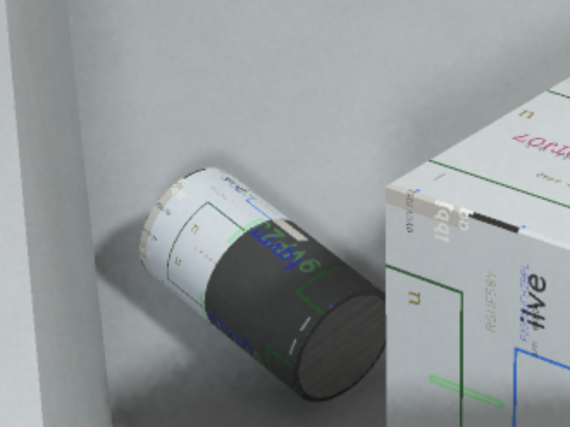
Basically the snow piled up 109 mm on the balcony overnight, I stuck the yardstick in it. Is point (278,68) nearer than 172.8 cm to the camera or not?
yes

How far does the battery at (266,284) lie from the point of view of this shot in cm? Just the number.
80.5

